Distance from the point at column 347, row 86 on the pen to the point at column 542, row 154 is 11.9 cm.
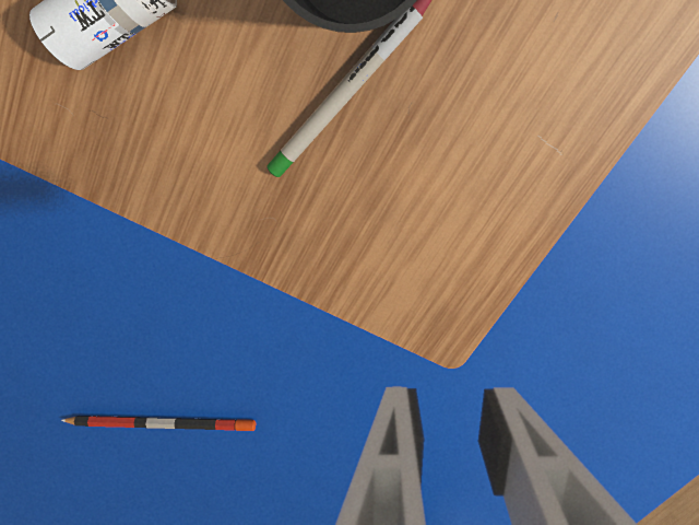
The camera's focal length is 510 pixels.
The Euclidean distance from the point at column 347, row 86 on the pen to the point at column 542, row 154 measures 11.9 cm.
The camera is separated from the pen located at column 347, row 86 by 27.7 cm.
